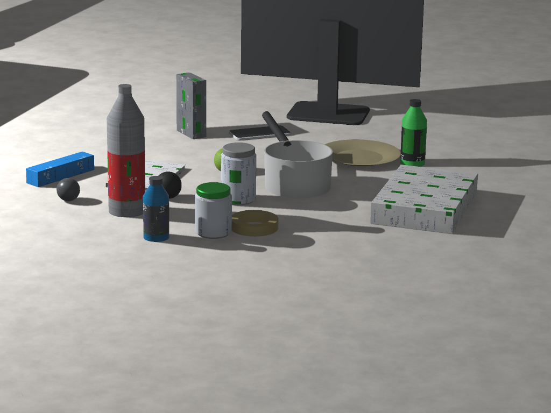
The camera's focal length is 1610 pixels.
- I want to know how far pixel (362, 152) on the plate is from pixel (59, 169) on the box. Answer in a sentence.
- The straight-line distance between pixel (362, 152) on the plate and pixel (59, 169) on the box is 0.81 meters.
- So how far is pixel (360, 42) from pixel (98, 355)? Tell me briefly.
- Straight-line distance, pixel (360, 42) to pixel (98, 355): 1.71 meters.
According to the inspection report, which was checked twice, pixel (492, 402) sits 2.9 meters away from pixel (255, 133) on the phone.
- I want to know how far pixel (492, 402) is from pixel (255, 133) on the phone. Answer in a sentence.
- Between pixel (255, 133) on the phone and pixel (492, 402), the distance is 2.9 meters.
